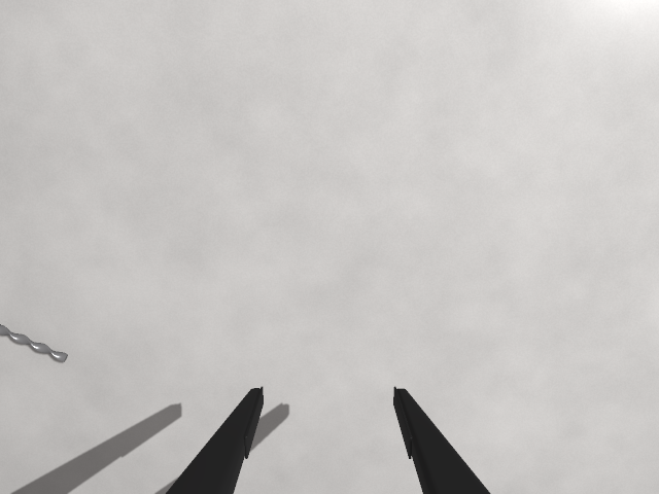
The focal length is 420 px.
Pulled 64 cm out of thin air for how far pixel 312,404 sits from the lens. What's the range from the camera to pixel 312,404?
22.2 cm.
